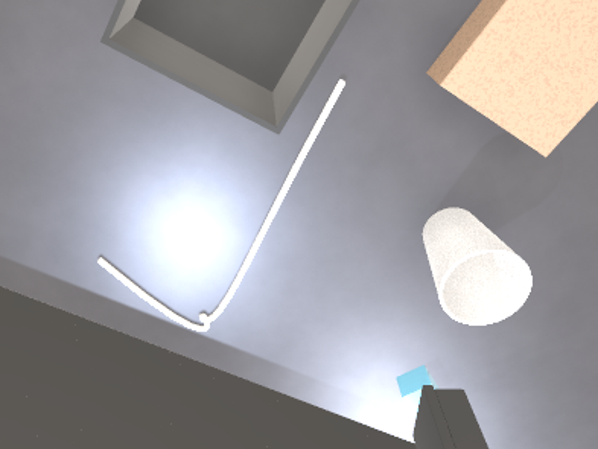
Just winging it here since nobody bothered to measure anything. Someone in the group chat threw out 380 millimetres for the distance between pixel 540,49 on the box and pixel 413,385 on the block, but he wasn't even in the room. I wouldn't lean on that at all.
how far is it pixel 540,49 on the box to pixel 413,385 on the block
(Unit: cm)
35.3
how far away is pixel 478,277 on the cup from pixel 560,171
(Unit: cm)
12
